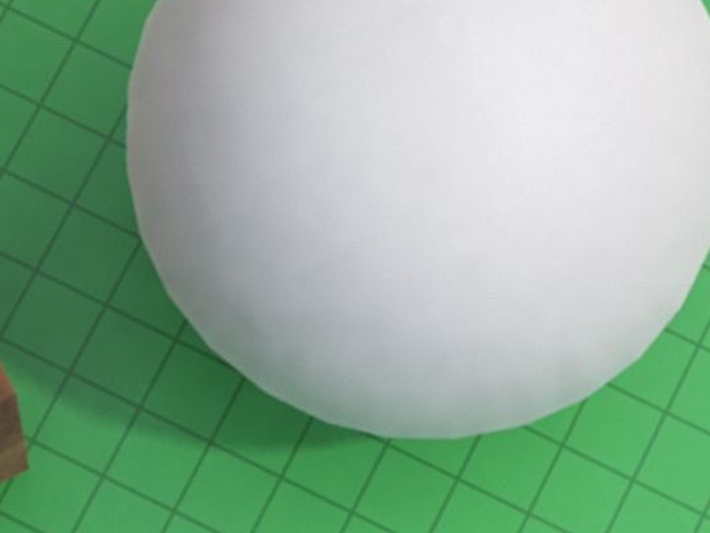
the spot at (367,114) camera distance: 14 inches
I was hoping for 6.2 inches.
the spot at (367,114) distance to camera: 14 inches
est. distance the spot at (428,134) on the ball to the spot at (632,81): 0.9 inches
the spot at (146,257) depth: 16.4 inches
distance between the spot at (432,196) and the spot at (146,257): 2.8 inches
